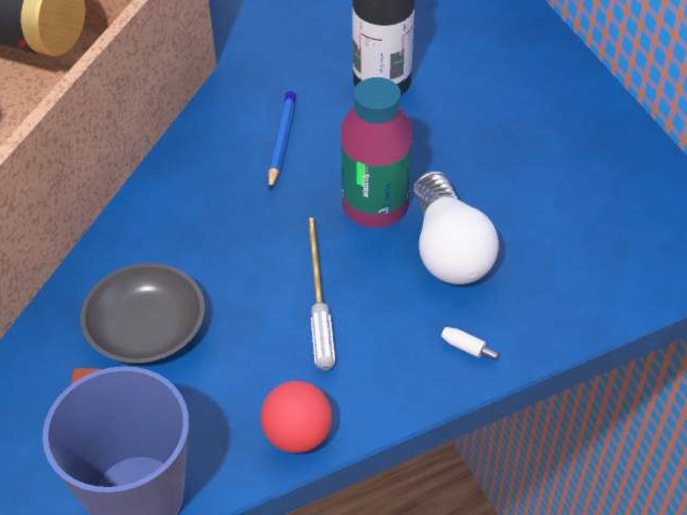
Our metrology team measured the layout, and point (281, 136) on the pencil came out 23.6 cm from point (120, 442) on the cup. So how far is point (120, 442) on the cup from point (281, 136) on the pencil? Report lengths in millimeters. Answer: 236 millimetres.
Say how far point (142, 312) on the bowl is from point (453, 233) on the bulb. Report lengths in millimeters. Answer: 179 millimetres.
